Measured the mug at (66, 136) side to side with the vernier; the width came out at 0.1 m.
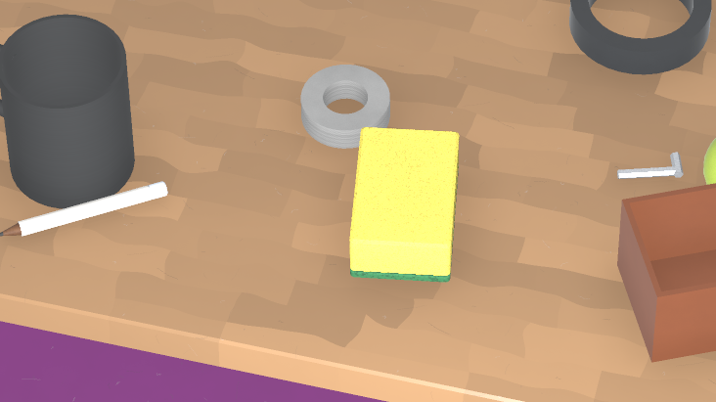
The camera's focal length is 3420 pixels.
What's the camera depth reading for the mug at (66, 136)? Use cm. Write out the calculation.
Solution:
Physical size ~ 10.0 cm (given)
Opposite edges: (6, 135), (127, 85)
Size in pixels = sqrt((127 - 6)**2 + (135 - 85)**2) = 131 px
Depth = focal length * physical size / size in pixels = 3420 * 10.0 / 131 = 261.1 cm
